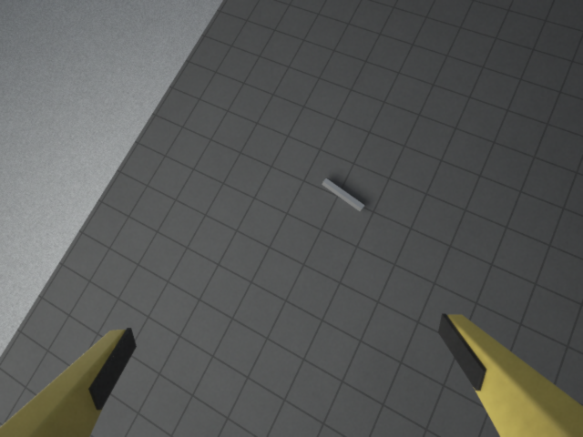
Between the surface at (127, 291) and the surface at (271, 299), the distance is 13.6cm.
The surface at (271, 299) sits 27.4cm from the camera.
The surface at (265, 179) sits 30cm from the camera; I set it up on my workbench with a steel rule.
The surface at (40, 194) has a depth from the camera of 126.5cm.
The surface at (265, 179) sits 30cm from the camera.
